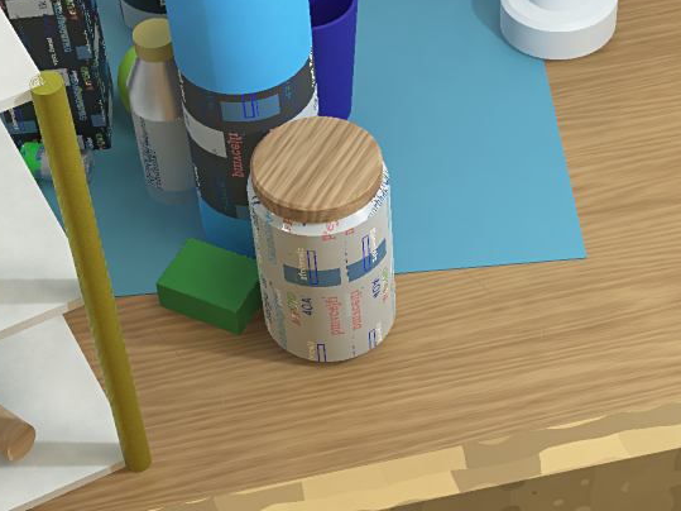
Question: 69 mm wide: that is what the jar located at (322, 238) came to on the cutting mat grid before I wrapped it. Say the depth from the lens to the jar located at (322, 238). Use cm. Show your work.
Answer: True size = 6.9 cm (your figure)
Opposite edges: (256, 248), (391, 229)
Apparent size = sqrt((391 - 256)^2 + (248 - 229)^2) = 136 px
Focal length ≈ 1720 px
Distance = focal length * true size / apparent size = 1720 * 6.9 / 136 = 87.3 cm
